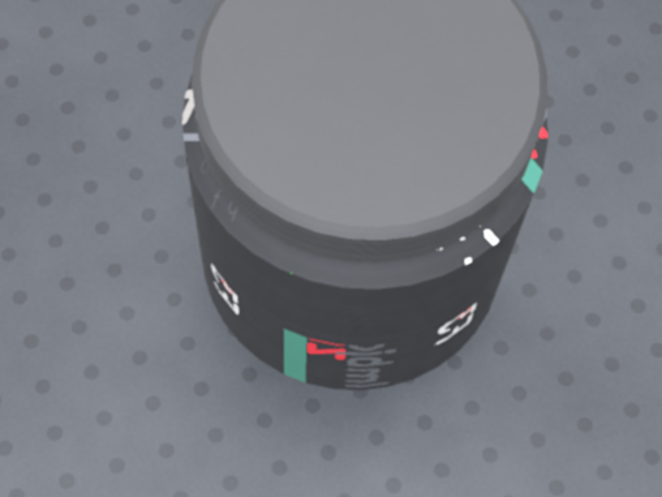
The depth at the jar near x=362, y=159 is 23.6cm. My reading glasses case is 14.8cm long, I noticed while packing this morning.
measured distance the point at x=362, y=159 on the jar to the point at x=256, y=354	7.9cm
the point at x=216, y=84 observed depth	24.1cm
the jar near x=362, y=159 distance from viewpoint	23.6cm
